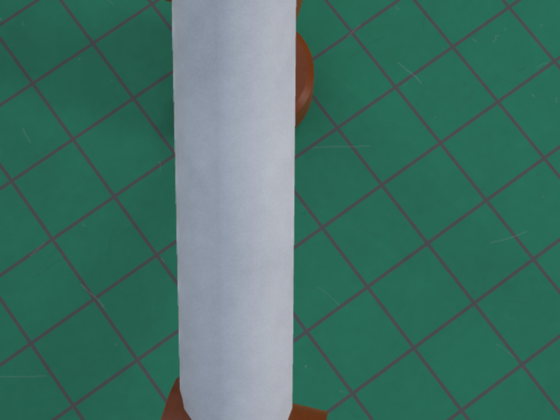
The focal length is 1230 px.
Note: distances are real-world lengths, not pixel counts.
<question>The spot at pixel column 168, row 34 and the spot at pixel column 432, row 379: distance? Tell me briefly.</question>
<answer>About 0.278 m apart.</answer>
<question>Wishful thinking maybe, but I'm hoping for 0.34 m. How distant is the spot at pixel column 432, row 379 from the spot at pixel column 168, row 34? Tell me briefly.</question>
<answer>Approximately 0.278 m.</answer>
